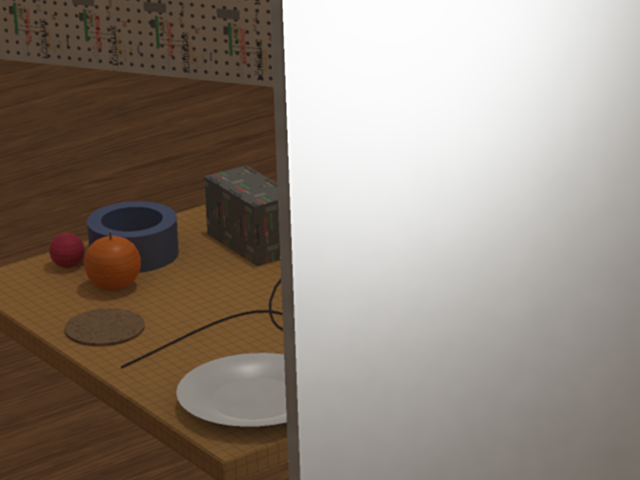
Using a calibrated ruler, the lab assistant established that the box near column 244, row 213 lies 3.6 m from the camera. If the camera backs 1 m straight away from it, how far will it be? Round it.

4.6 m

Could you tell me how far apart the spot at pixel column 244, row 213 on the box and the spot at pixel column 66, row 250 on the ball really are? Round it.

0.3 m

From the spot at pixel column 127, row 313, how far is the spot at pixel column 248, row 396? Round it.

0.3 m

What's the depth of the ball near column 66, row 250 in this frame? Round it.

3.6 m

